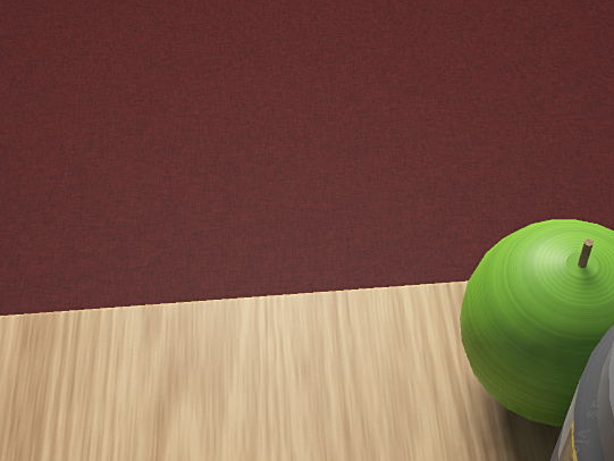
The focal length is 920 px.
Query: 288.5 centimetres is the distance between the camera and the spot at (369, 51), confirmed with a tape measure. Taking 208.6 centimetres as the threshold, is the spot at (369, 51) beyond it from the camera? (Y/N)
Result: Y.
